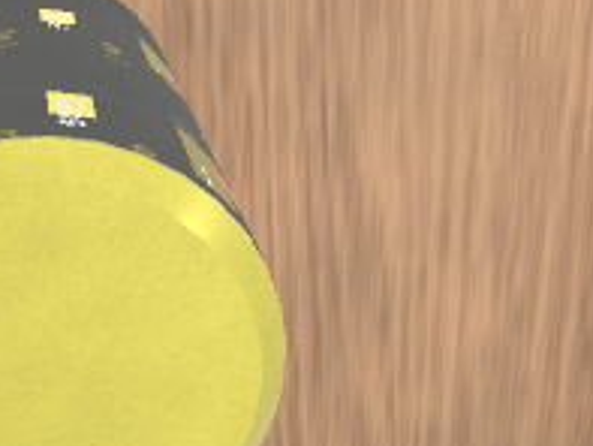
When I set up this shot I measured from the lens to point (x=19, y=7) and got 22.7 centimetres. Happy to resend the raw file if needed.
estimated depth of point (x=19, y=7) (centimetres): 22.7
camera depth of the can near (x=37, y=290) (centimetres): 15.4
